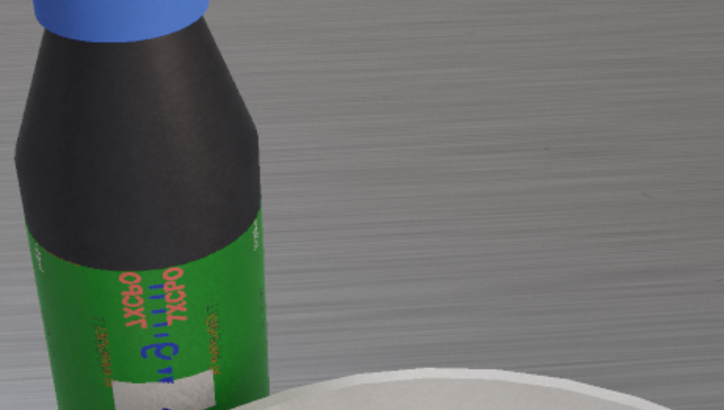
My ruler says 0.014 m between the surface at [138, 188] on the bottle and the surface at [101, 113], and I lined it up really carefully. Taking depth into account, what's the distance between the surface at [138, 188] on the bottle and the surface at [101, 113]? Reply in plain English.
I get 0.014 m.
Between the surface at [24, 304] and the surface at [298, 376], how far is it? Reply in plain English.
0.081 m
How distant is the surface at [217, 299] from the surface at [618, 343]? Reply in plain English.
Straight line: 0.136 m.
